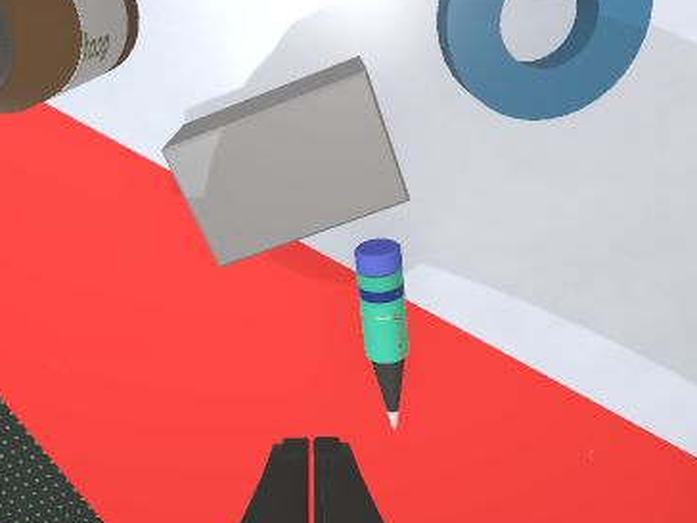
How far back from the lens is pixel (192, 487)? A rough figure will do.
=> 0.31 m
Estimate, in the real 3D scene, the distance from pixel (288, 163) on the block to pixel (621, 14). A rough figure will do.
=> 0.12 m
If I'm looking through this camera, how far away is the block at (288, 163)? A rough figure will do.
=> 0.2 m
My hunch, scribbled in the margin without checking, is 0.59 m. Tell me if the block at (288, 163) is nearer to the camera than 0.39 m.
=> Yes
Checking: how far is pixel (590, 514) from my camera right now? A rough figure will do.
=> 0.33 m
